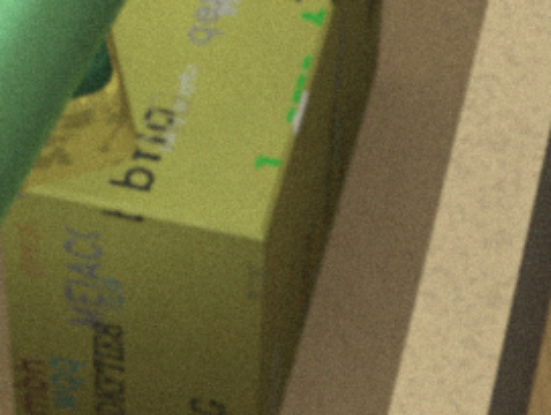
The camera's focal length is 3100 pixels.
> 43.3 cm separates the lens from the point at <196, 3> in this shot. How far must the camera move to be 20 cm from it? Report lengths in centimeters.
It works out to 23.3 cm.
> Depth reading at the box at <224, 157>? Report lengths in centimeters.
It's 41.7 cm away.
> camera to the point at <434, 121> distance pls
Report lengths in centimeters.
Depth: 51.1 cm.
